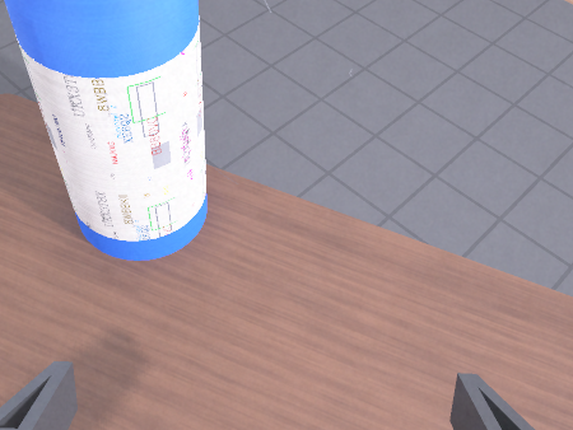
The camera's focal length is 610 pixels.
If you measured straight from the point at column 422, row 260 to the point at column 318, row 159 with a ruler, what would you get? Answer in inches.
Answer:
3
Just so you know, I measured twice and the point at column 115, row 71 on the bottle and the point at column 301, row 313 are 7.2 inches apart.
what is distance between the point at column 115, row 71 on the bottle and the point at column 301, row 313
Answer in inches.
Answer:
7.2
